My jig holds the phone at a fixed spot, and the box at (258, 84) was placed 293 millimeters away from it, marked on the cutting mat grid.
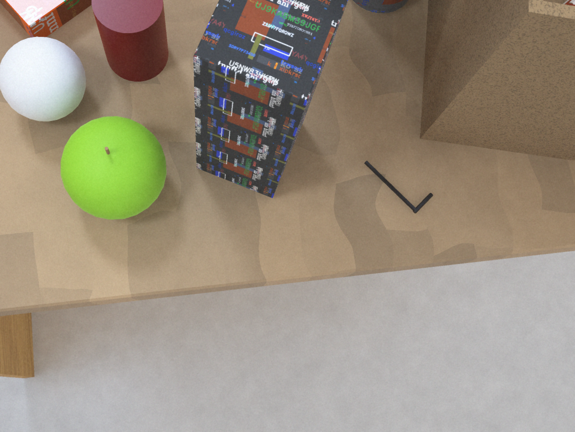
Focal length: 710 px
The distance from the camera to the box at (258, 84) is 293 millimeters.
